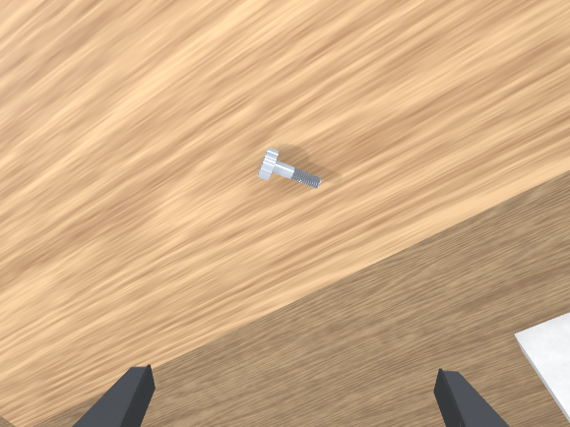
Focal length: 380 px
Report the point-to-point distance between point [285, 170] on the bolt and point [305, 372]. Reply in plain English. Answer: roughly 138.2 cm
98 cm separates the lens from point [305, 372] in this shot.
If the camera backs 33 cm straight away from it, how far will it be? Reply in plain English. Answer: That comes to 131 cm.
